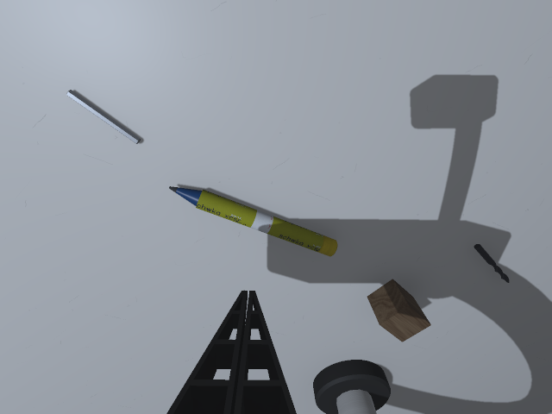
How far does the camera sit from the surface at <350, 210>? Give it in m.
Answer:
Depth: 0.223 m.
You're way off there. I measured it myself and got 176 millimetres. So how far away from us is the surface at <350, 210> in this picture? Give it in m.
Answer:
The camera is 0.176 m from the surface at <350, 210>.
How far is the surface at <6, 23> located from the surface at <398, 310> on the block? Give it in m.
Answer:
I get 0.265 m.
